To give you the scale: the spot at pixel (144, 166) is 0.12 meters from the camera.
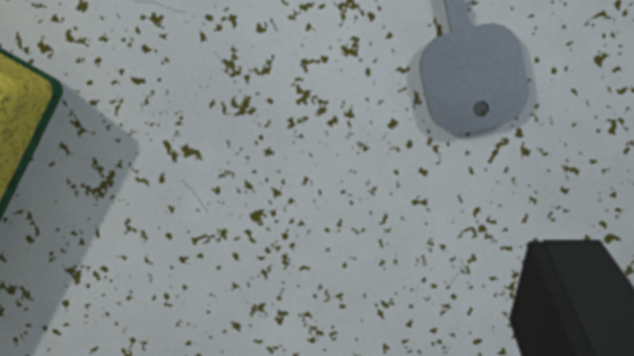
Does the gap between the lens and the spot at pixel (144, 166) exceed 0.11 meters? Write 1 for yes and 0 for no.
1
